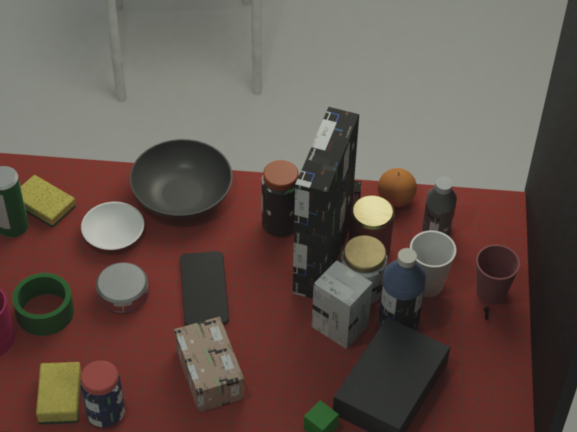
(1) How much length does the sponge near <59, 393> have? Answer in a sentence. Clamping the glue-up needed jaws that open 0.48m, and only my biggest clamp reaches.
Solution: Along its longest axis, the sponge near <59, 393> measures 0.1m.
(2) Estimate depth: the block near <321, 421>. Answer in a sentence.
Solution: The block near <321, 421> sits 2.09m from the camera.
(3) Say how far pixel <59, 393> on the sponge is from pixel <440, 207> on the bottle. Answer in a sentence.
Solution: The 3D distance between pixel <59, 393> on the sponge and pixel <440, 207> on the bottle comes to 0.7m.
